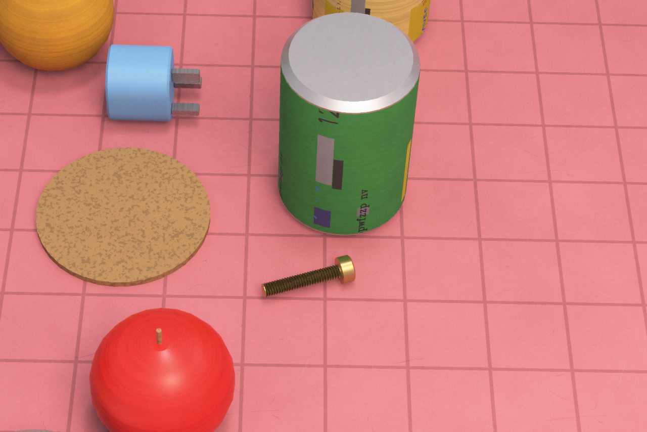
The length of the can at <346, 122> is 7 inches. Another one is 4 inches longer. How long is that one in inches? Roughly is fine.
11 inches.
